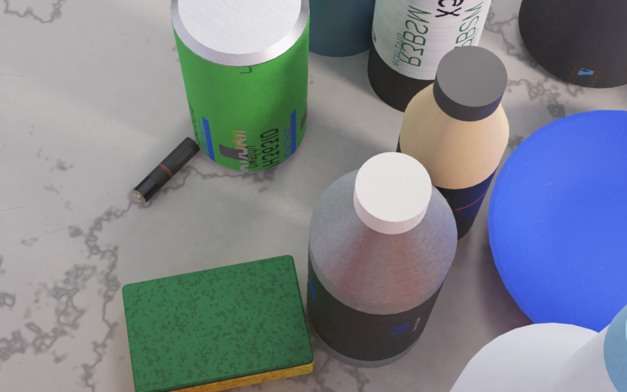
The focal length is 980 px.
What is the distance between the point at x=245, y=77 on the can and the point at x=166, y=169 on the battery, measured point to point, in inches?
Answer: approx. 4.3 inches
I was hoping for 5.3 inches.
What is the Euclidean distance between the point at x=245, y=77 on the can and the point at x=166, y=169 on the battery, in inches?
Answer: approx. 4.3 inches
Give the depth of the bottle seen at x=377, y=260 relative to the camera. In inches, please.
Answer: approx. 15.9 inches
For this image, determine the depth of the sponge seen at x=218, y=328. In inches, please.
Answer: approx. 19.6 inches
